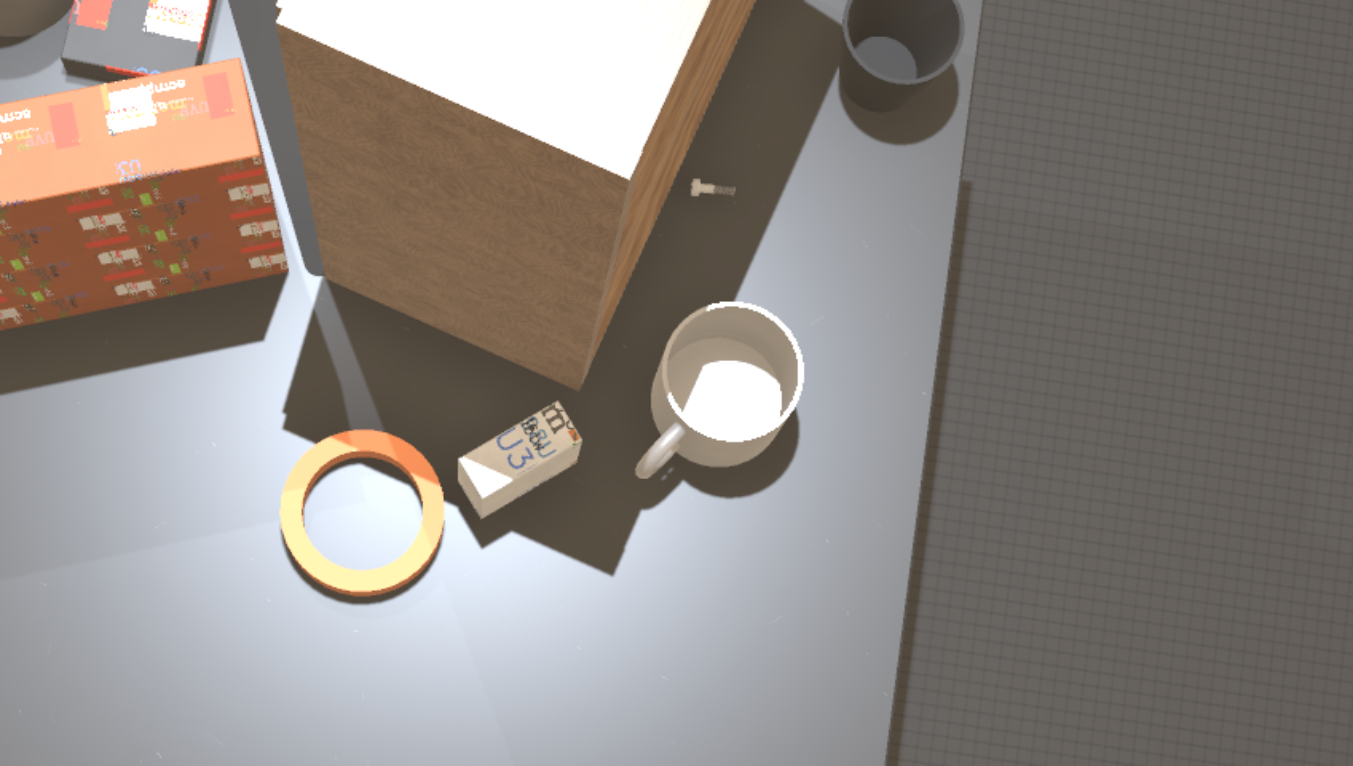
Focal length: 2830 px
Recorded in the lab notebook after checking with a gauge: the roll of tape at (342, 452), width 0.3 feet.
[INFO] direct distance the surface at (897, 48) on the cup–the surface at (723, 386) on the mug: 0.8 feet
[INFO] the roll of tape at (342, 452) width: 0.3 feet
